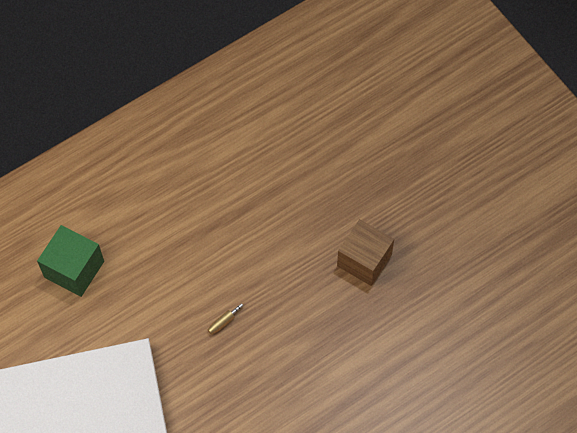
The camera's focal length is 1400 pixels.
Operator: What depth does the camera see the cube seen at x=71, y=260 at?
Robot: about 1.3 m
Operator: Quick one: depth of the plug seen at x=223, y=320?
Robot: about 1.31 m
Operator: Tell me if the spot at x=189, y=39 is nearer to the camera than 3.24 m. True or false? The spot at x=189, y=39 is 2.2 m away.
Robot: true
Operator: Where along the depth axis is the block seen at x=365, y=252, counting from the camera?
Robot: about 1.28 m
